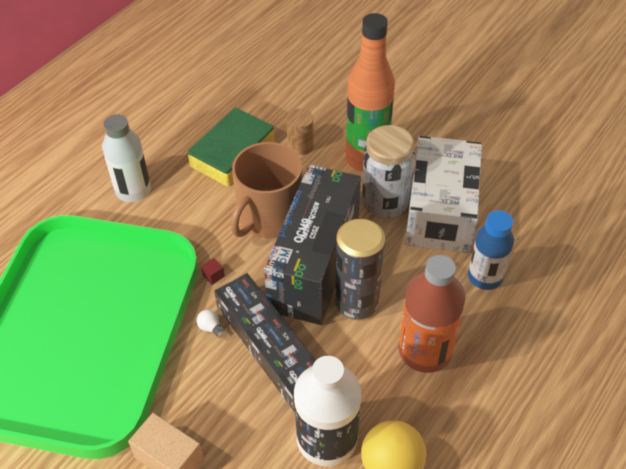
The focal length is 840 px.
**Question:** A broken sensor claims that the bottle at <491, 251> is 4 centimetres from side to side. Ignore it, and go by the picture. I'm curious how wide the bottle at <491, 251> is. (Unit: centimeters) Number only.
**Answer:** 4.3

